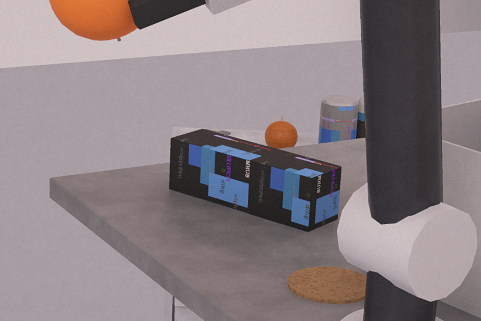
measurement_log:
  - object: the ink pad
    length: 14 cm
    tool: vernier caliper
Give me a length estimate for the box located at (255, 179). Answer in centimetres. 23 cm
